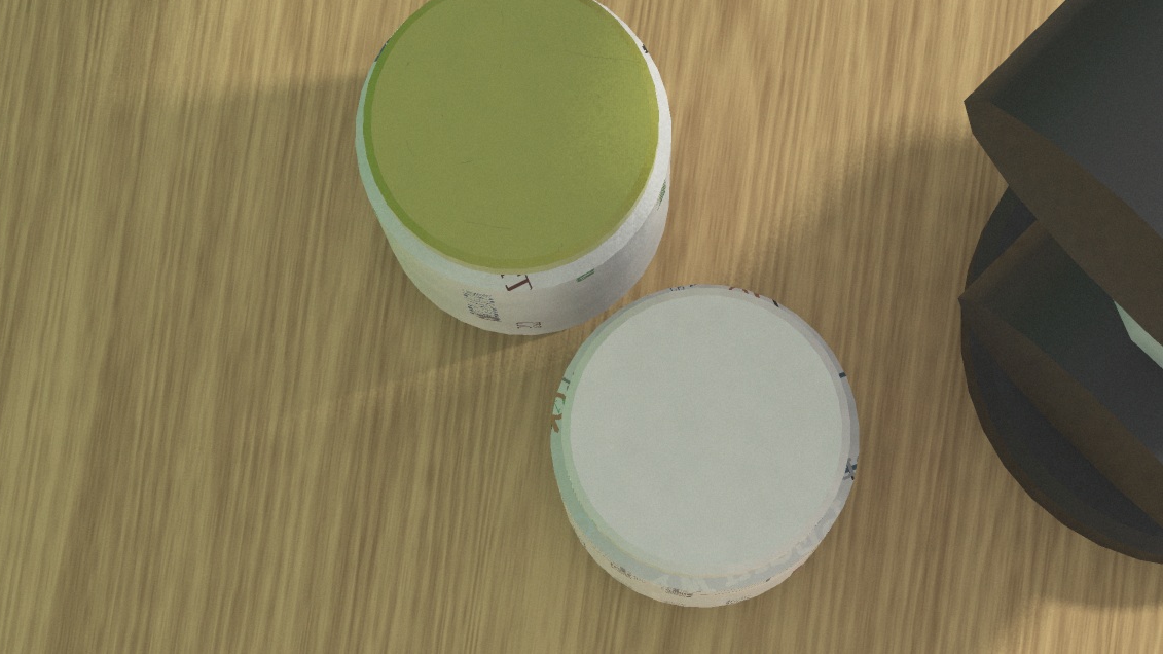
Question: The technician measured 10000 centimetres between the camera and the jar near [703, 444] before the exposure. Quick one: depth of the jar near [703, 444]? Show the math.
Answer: 10000 centimetres can't be right, so I'll go by the picture.
True size ≈ 7.2 cm
Edge pixels: (561, 492), (852, 395)
Apparent size = √((852 − 561)² + (492 − 395)²) = 307 px
Focal length ≈ 4410 px
Depth = focal length × true size / apparent size = 4410 × 7.2 / 307 = 103.4 cm
